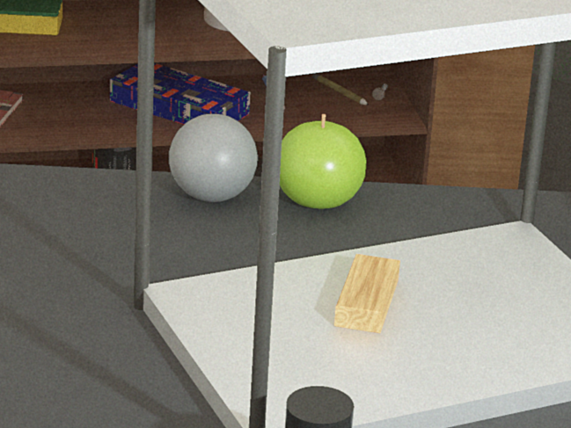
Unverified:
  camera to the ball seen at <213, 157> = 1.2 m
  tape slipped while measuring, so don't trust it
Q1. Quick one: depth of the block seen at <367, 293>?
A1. Its depth is about 1.328 m.

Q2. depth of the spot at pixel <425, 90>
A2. 3.061 m, roughly.

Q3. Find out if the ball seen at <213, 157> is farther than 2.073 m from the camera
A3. no

